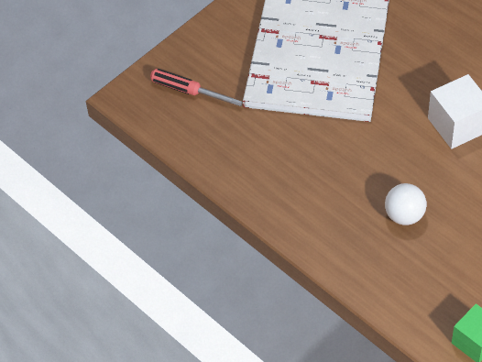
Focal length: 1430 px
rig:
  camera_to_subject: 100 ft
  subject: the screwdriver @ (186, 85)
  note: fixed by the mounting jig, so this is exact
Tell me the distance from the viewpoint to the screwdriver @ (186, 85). That 100 ft doesn't fit this picture. I'd estimate 4.8 ft.
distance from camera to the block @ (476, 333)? The camera is 4.2 ft from the block @ (476, 333).
